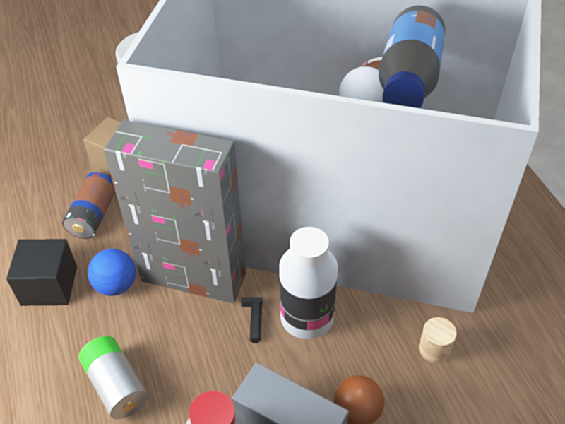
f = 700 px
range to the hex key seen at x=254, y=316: 0.617 metres.
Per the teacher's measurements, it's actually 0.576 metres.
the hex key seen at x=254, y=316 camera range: 0.576 metres.
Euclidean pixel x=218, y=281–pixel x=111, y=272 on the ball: 0.088 metres.
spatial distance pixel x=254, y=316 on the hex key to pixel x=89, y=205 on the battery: 0.186 metres.
